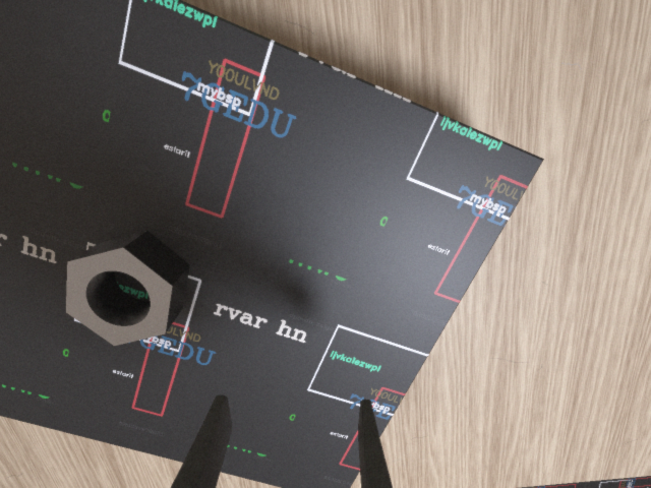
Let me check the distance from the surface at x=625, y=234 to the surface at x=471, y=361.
About 10.1 centimeters
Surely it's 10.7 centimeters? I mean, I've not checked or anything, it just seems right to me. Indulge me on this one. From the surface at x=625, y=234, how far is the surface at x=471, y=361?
About 10.1 centimeters
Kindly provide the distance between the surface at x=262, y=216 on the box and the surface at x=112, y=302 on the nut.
About 6.1 centimeters
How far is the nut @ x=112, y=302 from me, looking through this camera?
About 12.6 centimeters
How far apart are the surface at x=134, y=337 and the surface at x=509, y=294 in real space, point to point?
About 17.6 centimeters
